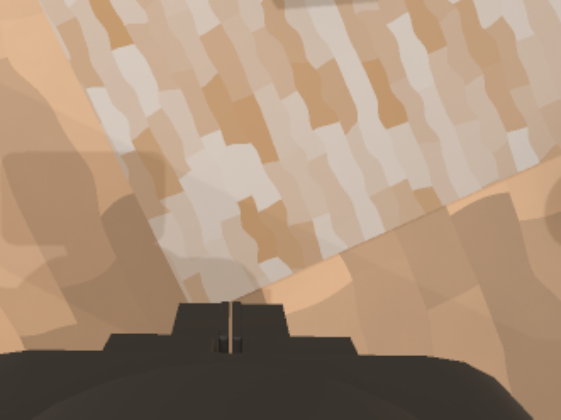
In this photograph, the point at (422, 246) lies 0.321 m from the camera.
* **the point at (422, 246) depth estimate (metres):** 0.321
